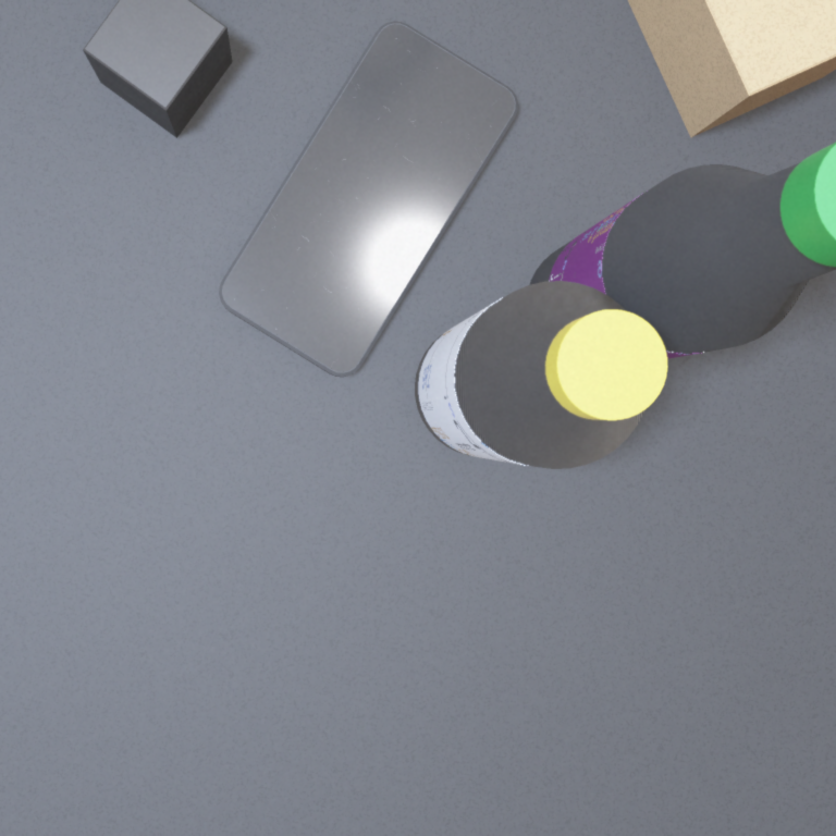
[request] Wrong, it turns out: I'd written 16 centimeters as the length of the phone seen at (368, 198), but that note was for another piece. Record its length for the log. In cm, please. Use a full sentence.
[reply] The overall length of the phone seen at (368, 198) works out to 15.2 centimeters.
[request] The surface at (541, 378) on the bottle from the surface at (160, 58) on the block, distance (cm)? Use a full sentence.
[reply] The distance from the surface at (541, 378) on the bottle to the surface at (160, 58) on the block is 22.6 centimeters.
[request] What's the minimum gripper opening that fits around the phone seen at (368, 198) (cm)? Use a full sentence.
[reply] The span of the phone seen at (368, 198) from edge to edge is 7.2 centimeters.
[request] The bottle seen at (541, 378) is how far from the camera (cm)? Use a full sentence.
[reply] Along the camera's viewing axis, the bottle seen at (541, 378) is 30.5 centimeters out.
